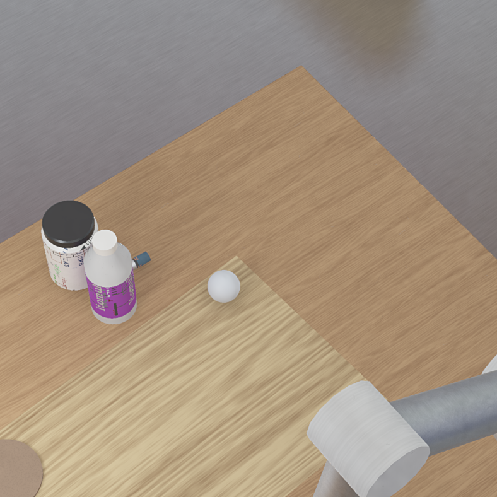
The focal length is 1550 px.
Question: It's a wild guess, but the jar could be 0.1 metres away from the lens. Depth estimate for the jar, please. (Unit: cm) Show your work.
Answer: Physical size ≈ 6.1 cm
Opposite edges: (43, 245), (92, 245)
Size in the image = 92 - 43 = 49 px
Depth = focal length · physical size / size in the image = 1550 · 6.1 / 49 = 193.0 cm
